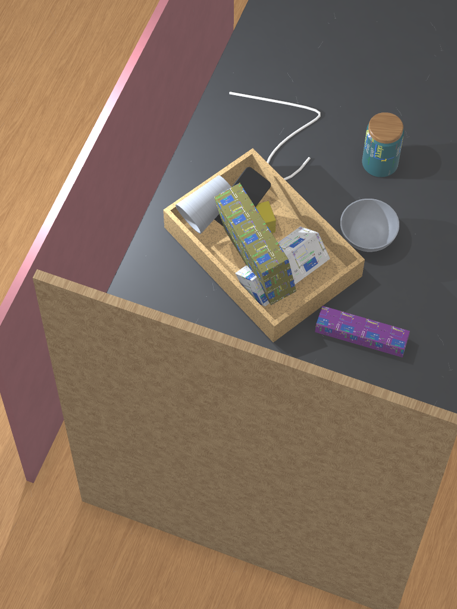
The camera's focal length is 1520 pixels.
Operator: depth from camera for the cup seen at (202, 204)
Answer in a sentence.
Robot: I'd estimate 3.32 metres.
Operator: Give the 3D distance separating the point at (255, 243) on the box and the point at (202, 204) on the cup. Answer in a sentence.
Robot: I'd say 0.2 metres.
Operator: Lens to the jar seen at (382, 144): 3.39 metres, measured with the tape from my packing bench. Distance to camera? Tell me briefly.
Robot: 3.39 metres.
